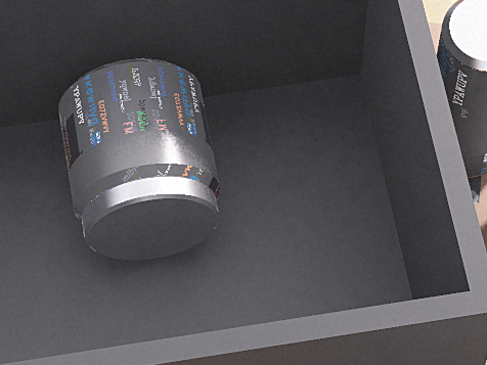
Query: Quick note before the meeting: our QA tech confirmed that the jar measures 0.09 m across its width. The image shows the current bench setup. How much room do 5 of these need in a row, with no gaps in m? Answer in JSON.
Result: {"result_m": 0.45}
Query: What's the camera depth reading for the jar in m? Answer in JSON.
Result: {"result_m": 1.2}
